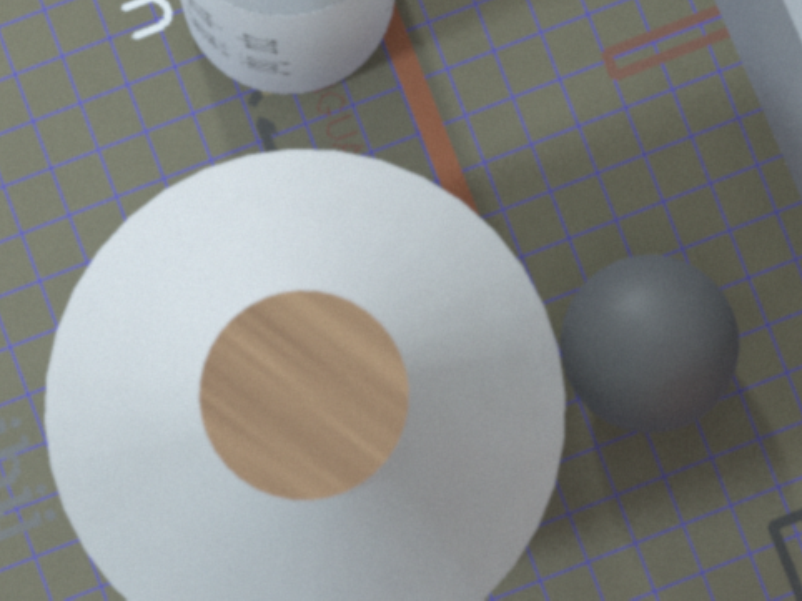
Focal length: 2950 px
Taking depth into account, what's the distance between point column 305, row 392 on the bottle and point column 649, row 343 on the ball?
28.1 cm
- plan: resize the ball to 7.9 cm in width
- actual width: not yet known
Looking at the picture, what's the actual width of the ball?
Close to 4.2 cm.
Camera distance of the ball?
The depth is 69 cm.
